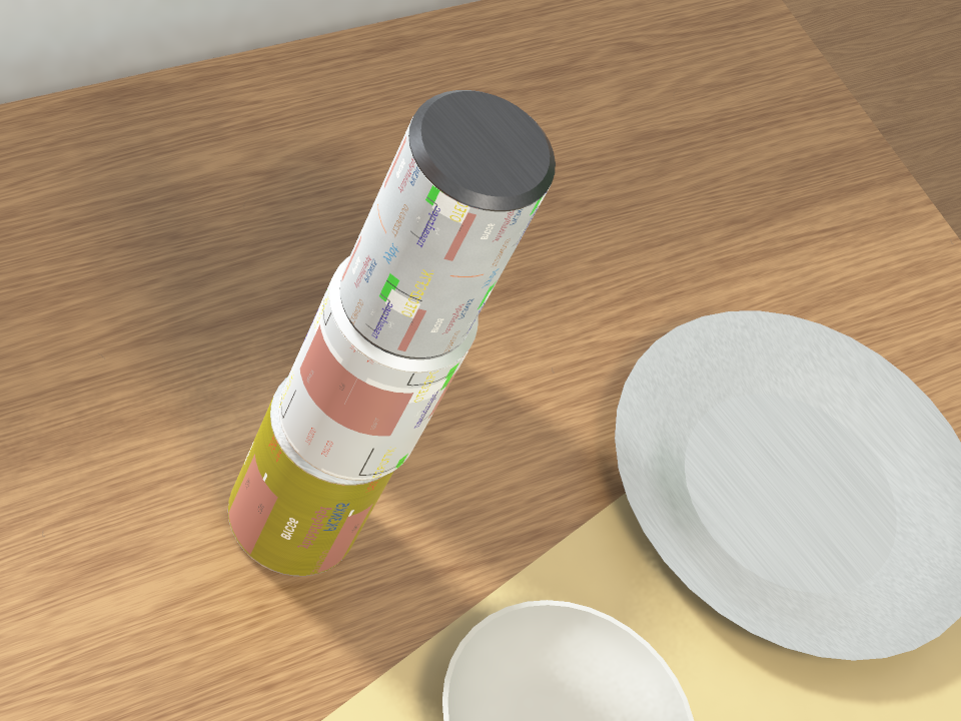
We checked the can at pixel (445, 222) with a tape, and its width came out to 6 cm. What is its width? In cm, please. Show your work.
Real size = 6.0 cm (from the question)
So the width is 6.0 cm.
